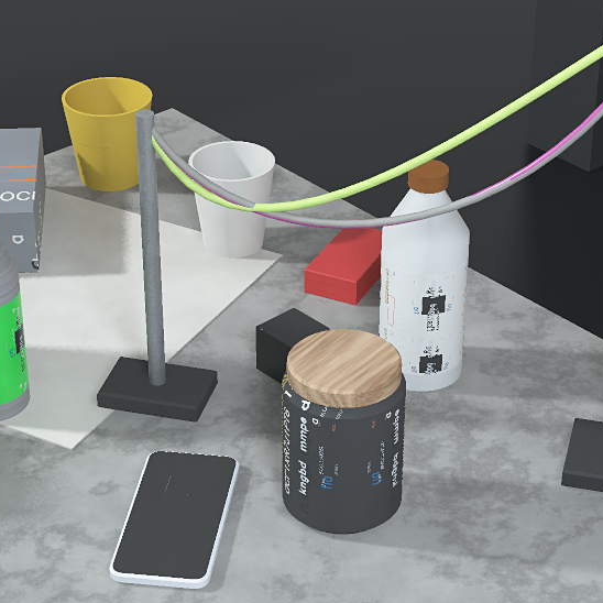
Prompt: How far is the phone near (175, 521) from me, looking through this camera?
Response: Roughly 1.29 meters from the viewpoint.

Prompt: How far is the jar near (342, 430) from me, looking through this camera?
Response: It's 1.24 meters away.

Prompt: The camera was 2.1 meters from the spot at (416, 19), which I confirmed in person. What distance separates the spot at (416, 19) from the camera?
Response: The depth is 2.1 meters.

